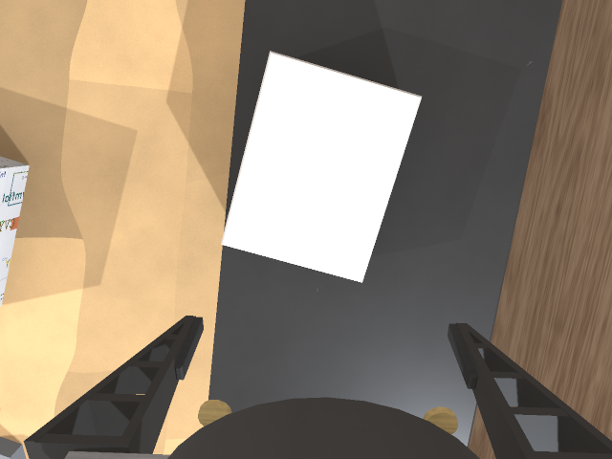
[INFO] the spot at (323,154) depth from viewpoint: 9 inches
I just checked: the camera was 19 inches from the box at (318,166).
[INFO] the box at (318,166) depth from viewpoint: 19 inches
